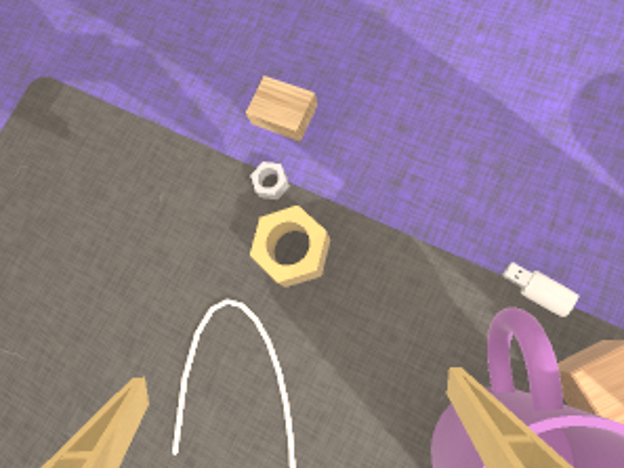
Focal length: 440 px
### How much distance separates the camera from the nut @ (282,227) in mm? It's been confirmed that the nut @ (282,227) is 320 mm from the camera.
320 mm

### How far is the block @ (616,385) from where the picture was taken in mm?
approx. 241 mm

